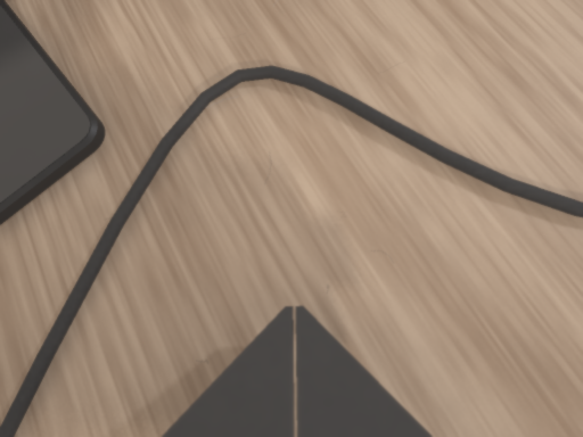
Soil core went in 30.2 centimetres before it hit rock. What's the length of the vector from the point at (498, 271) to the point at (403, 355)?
approximately 4.3 centimetres

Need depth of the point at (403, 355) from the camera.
approximately 10.7 centimetres

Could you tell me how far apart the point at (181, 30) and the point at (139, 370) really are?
approximately 14.3 centimetres

